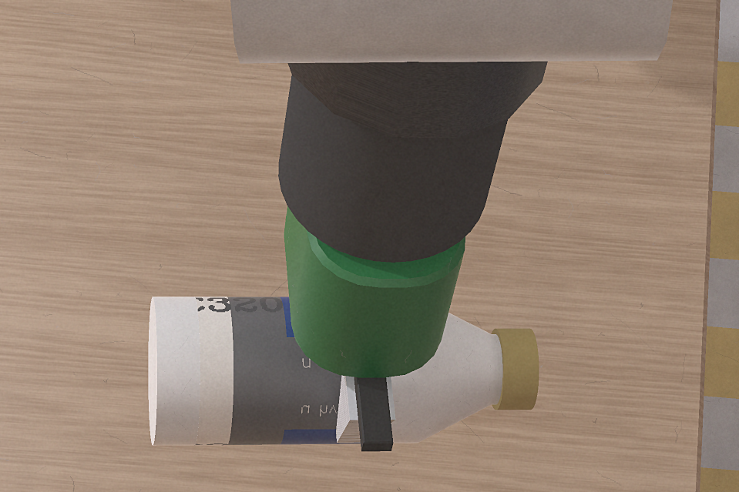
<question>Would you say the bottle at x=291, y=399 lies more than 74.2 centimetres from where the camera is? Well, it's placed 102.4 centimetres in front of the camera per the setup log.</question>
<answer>Yes</answer>
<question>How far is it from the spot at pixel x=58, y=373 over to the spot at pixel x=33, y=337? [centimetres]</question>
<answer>2.3 centimetres</answer>
